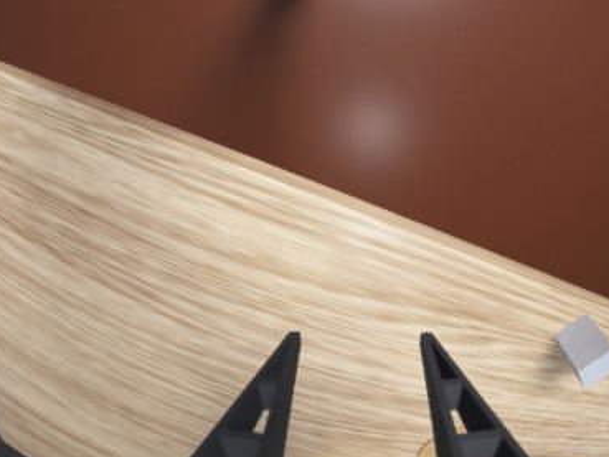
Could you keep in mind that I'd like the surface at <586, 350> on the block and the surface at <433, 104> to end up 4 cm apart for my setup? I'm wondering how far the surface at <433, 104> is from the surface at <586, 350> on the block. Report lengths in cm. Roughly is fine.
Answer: 66 cm
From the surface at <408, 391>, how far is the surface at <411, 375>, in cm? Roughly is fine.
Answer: 2 cm
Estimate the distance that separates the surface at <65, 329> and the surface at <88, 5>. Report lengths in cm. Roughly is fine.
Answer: 85 cm
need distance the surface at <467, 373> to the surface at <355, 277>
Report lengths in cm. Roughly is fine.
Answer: 14 cm
